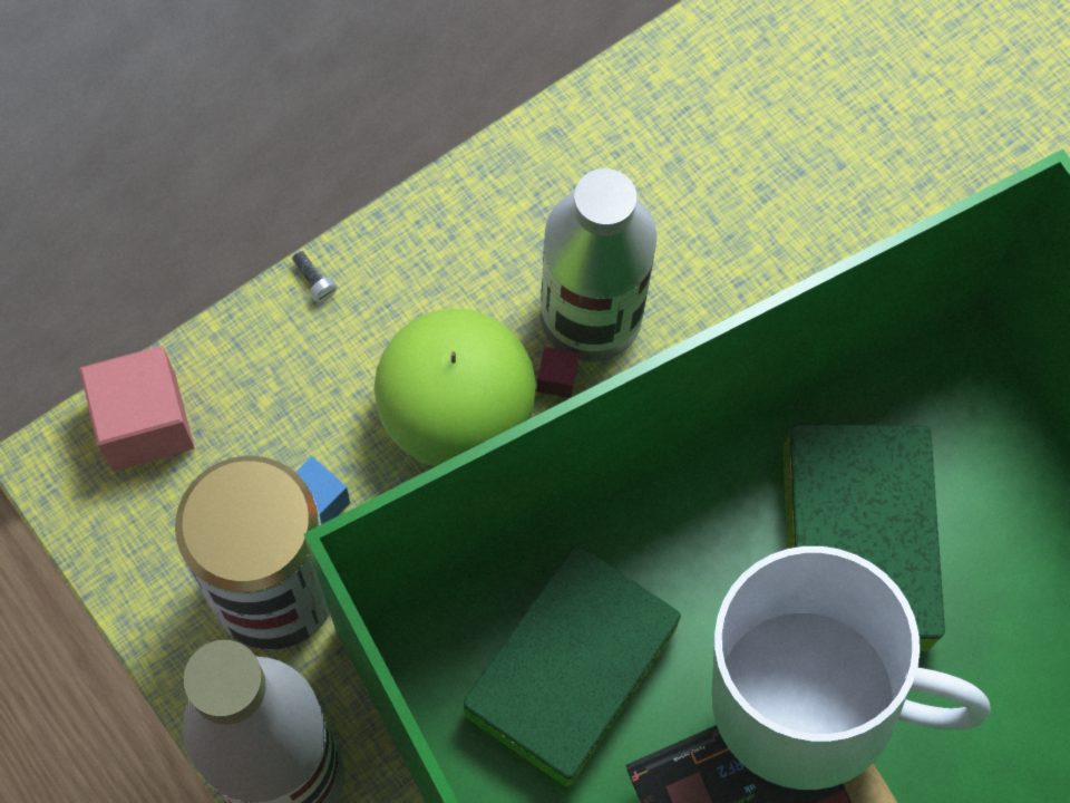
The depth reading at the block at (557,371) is 0.999 meters.
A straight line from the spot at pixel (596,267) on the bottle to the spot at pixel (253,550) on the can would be 0.22 meters long.
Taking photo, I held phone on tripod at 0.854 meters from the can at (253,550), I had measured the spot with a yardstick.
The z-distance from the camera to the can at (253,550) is 0.854 meters.
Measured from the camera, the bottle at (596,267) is 0.922 meters away.
